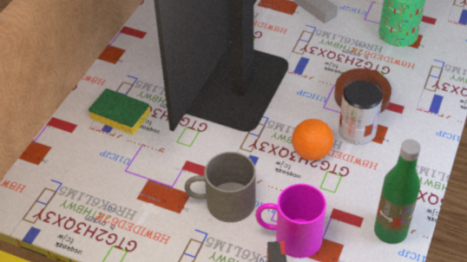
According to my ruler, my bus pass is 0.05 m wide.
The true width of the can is 0.07 m.
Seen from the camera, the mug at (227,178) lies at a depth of 1.39 m.
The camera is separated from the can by 1.41 m.
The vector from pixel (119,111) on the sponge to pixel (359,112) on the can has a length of 0.47 m.
